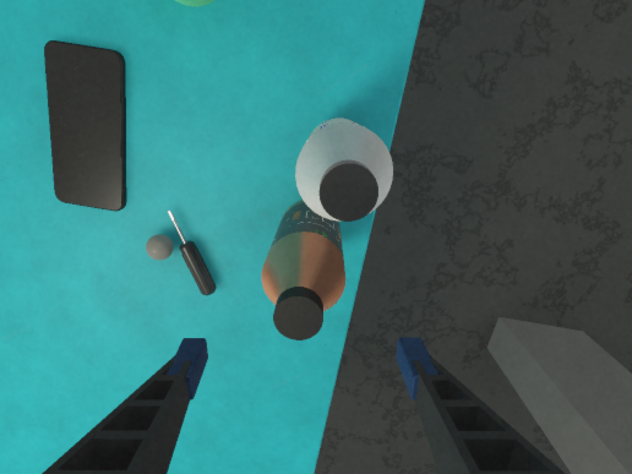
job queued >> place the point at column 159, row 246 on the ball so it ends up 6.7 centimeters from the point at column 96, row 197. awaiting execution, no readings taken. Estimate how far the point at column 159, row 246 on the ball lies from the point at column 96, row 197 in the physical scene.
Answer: It's about 8.5 centimeters.
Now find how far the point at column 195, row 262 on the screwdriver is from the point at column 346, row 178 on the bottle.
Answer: About 25.4 centimeters.
